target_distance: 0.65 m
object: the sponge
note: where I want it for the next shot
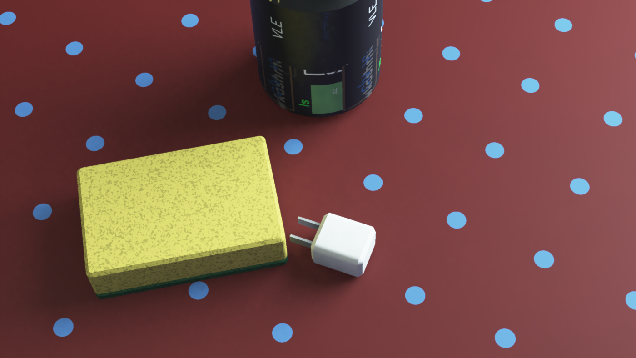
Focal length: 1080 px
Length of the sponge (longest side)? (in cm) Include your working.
Distance from the camera ≈ 61.6 cm
Edges: (82, 235), (277, 198)
Size in the image = √((277 − 82)² + (235 − 198)²) = 198 px
Actual size = distance from the camera × size in the image / focal length = 61.6 × 198 / 1080 = 11.3 cm
